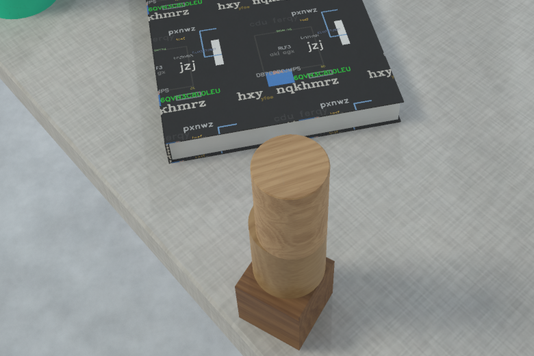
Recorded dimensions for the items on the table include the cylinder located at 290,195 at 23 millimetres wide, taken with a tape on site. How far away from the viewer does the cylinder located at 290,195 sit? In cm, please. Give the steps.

Physical size ≈ 2.3 cm (your figure)
Edges: (252, 196), (328, 196)
Size in the image = 328 - 252 = 76 px
Focal length ≈ 760 px
Distance = focal length * physical size / size in the image = 760 * 2.3 / 76 = 23.0 cm
